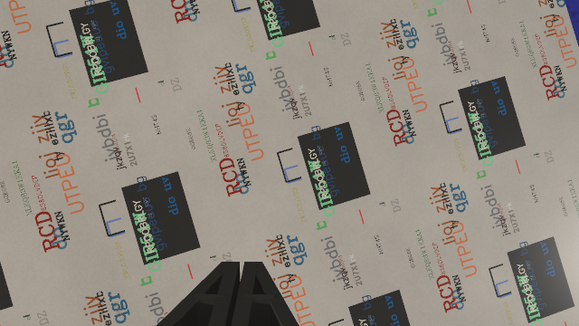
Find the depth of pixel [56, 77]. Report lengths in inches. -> 7.4 inches.
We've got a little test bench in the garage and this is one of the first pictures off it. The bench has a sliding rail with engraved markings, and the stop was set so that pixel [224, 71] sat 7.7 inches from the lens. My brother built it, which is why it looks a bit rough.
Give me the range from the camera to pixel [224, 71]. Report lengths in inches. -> 7.7 inches.
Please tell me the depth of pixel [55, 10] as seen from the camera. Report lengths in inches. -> 7.4 inches.
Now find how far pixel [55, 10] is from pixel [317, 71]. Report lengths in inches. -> 3.8 inches.
